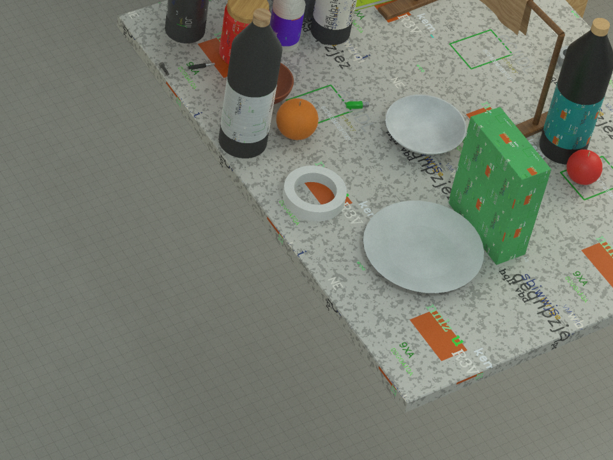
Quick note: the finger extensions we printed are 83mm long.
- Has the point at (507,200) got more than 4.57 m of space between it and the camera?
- nope
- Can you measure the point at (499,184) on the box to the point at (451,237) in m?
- 0.17 m
